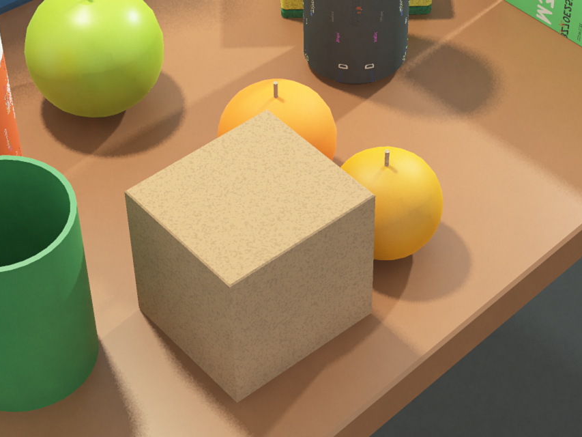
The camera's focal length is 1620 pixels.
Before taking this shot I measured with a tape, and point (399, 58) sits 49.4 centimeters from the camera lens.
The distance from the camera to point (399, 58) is 49.4 centimeters.
